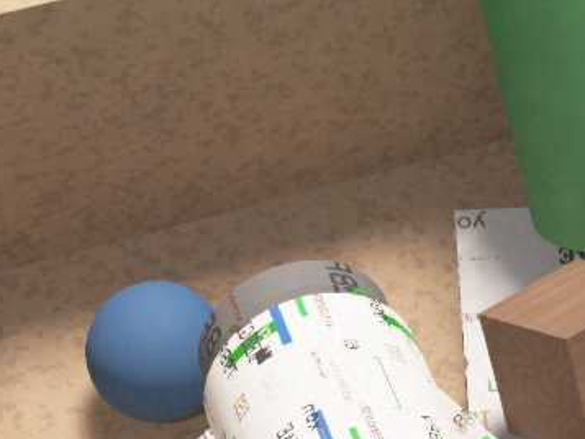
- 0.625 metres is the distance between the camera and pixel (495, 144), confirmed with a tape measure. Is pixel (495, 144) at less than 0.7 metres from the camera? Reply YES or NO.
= YES.
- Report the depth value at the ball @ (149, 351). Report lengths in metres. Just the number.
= 0.556
